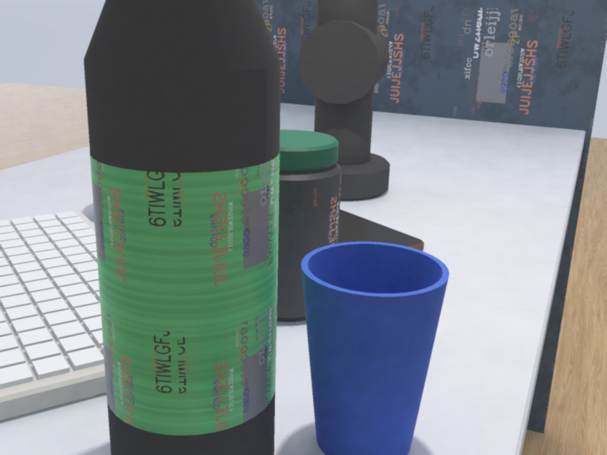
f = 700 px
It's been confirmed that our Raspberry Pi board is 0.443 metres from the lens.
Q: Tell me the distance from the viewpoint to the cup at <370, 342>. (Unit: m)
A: I'd say 0.302 metres.
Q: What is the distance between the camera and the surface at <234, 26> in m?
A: Maybe 0.25 metres.
